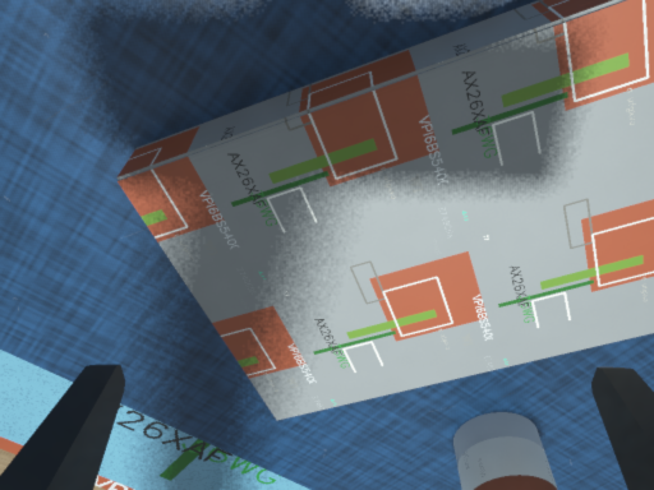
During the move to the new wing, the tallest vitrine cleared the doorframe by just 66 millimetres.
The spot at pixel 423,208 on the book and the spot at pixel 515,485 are 150 millimetres apart.
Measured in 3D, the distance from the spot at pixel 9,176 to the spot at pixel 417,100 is 158 millimetres.
